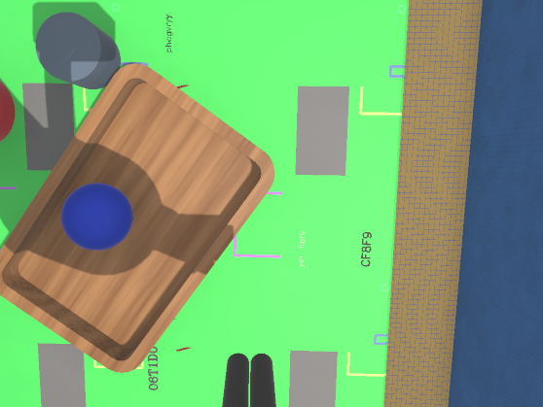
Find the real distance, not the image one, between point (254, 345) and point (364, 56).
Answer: around 0.196 m
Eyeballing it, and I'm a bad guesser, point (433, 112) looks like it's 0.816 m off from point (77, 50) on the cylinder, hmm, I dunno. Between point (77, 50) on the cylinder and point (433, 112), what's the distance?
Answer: around 0.829 m
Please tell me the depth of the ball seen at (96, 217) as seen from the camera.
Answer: around 0.23 m
